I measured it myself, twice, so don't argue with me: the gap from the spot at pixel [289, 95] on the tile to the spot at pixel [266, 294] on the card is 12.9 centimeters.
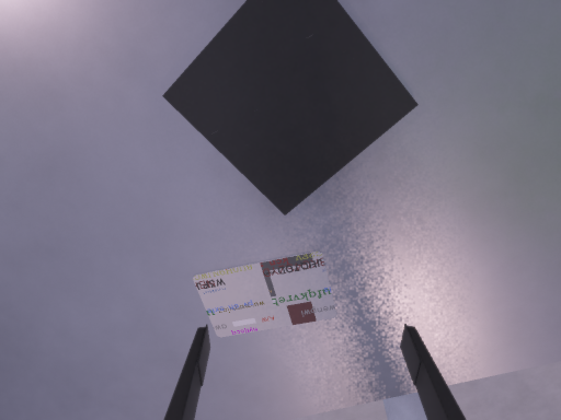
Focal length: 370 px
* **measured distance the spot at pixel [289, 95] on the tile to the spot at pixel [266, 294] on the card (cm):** 12.9
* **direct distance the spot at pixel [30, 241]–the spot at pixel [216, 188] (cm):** 12.8
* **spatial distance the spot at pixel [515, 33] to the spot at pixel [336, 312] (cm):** 18.5
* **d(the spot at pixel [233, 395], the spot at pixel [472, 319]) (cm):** 18.4
